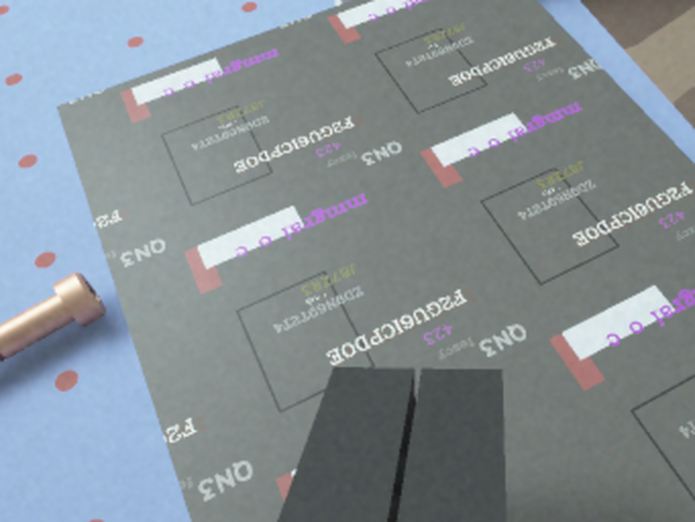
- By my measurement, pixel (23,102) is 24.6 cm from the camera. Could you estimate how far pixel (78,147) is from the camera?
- 19.3 cm
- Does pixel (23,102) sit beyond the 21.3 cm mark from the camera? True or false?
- true
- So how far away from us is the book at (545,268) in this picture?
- 15 cm
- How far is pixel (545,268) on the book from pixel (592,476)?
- 4.5 cm
